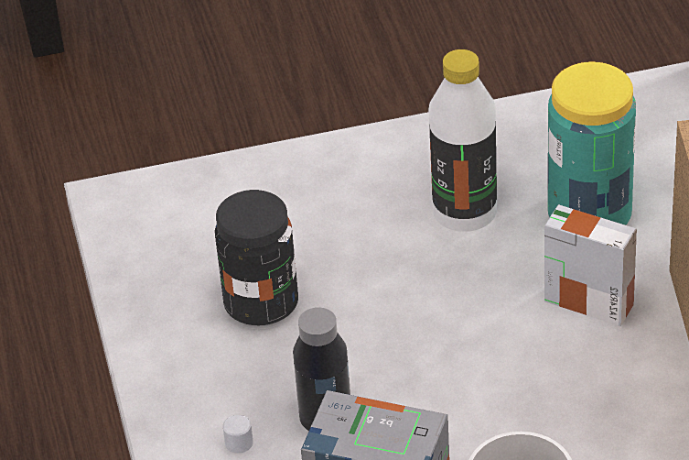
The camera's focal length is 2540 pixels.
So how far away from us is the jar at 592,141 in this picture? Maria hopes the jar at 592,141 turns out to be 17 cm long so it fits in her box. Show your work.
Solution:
Physical size ≈ 13.0 cm
Endpoints: (591, 213), (592, 62)
Size in pixels = √((592 - 591)² + (213 - 62)²) = 151 px
Depth = focal length · physical size / size in pixels = 2540 · 13.0 / 151 = 218.7 cm
